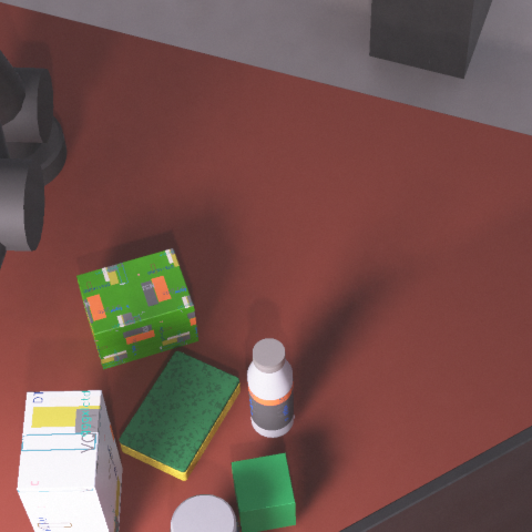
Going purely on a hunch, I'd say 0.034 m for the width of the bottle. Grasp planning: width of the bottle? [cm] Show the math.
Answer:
Distance from the camera ≈ 130.1 cm
Opposite edges: (248, 389), (292, 386)
Span in the image = sqrt((292 - 248)^2 + (389 - 386)^2) = 44 px
Focal length ≈ 1390 px
Physical span = distance from the camera * span in the image / focal length = 130.1 * 44 / 1390 = 4.1 cm
